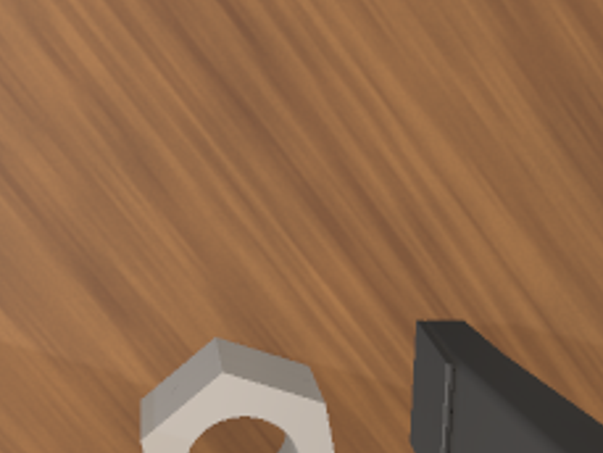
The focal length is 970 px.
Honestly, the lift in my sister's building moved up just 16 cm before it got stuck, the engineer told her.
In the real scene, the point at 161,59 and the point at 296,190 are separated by 3 cm, point to point.
